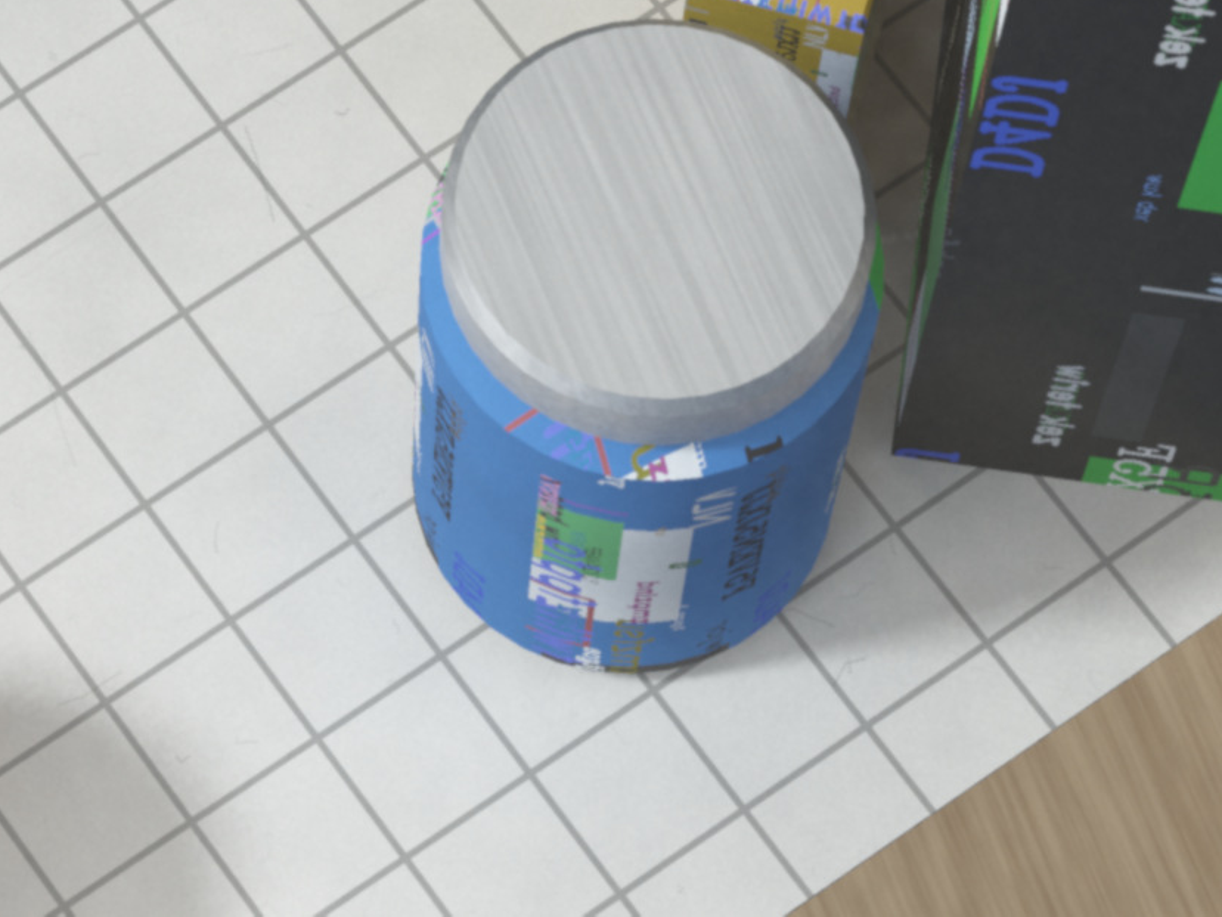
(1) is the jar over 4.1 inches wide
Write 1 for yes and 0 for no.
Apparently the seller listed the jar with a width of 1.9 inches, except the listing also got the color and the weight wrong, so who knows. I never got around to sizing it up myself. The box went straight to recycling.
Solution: 0.
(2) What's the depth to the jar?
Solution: 30.9 inches.
